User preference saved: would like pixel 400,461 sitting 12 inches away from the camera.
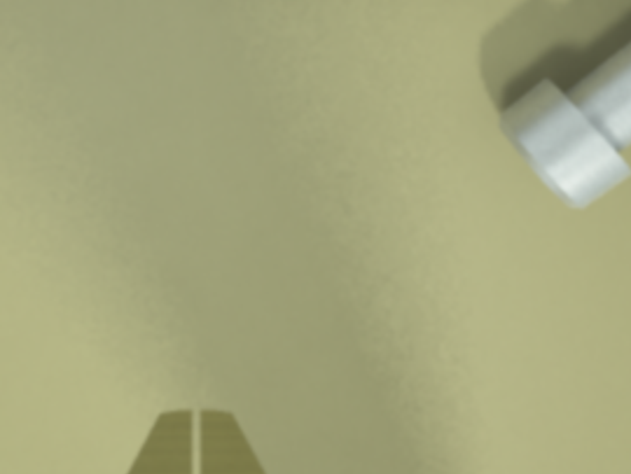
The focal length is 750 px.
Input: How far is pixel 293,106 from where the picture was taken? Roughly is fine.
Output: 8 inches
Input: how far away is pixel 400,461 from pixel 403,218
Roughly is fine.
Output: 4 inches
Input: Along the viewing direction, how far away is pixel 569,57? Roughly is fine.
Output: 8 inches
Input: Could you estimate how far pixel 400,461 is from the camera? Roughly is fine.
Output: 11 inches
